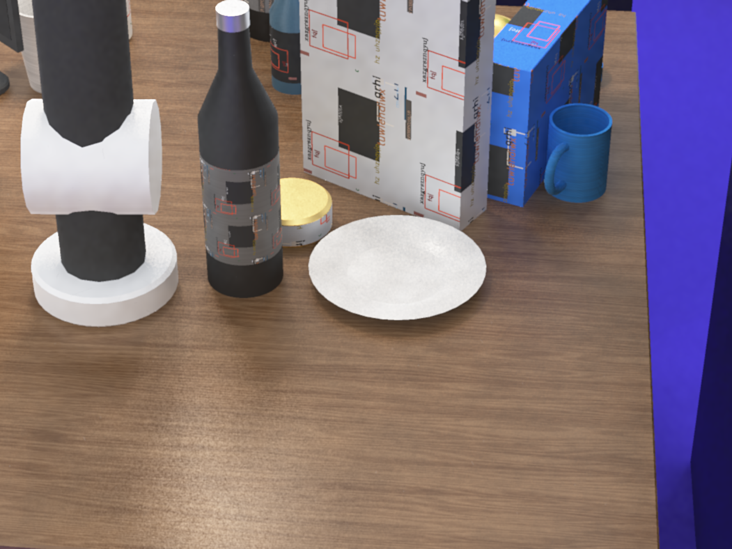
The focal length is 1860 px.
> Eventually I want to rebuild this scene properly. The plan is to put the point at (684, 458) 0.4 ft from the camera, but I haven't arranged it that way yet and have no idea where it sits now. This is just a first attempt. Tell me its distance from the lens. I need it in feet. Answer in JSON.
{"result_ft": 9}
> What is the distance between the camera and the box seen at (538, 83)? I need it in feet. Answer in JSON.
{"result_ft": 6.2}
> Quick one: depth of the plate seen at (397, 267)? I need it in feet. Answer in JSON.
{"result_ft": 6.1}
